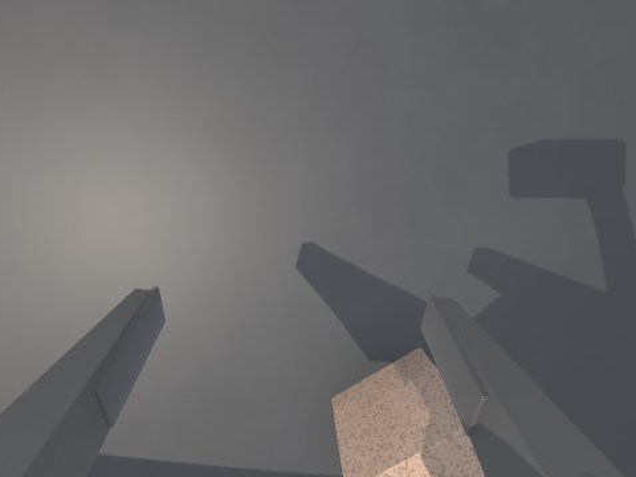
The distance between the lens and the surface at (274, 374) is 22 cm.
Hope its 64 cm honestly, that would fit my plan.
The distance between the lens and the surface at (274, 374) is 22 cm.
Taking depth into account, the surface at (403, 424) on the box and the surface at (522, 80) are 20 cm apart.
